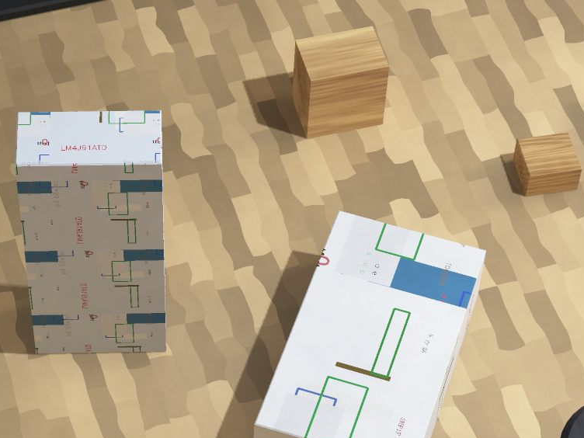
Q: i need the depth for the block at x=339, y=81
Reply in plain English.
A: The block at x=339, y=81 is at a depth of 1299 millimeters.
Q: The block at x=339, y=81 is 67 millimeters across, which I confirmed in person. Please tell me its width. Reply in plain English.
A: The true width of the block at x=339, y=81 is 67 millimeters.
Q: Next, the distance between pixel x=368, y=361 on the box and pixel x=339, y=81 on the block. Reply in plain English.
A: The 3D distance between pixel x=368, y=361 on the box and pixel x=339, y=81 on the block comes to 219 millimeters.
